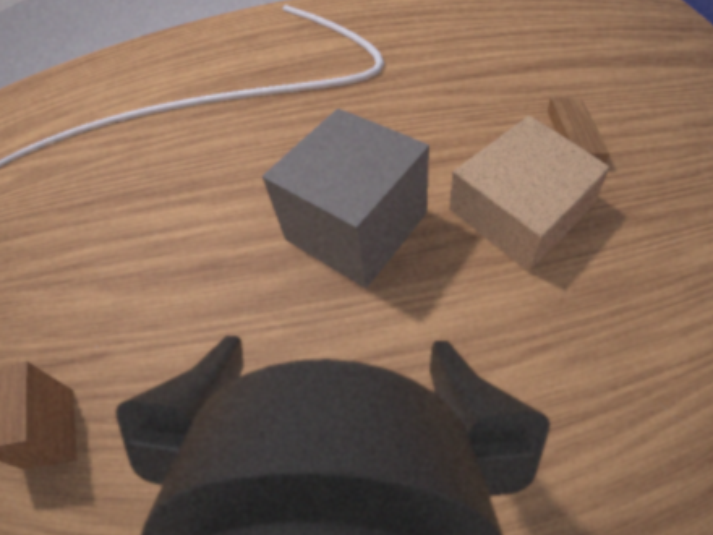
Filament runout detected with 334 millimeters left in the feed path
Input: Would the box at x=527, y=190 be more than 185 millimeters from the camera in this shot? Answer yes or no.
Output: Yes.
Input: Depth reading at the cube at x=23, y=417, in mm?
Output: 167
